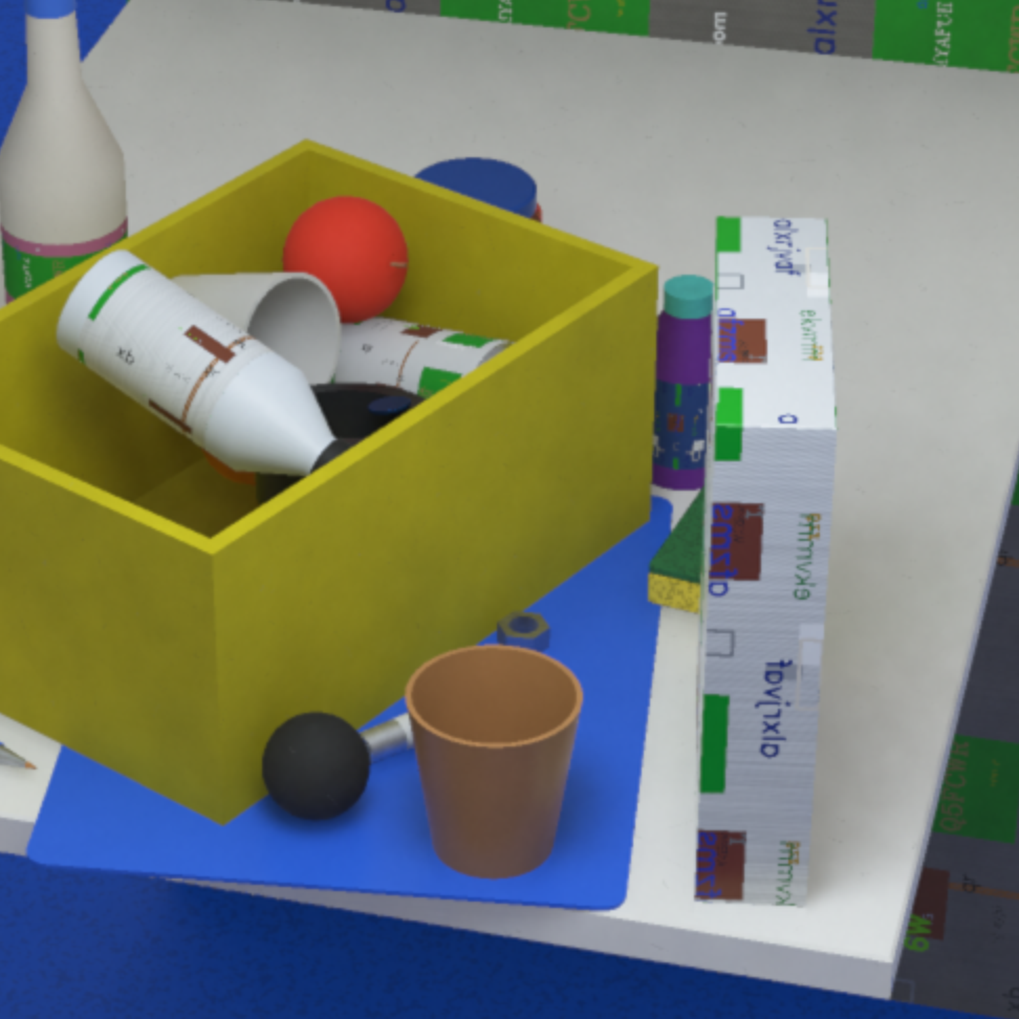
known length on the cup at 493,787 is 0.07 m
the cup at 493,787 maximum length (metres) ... 0.07
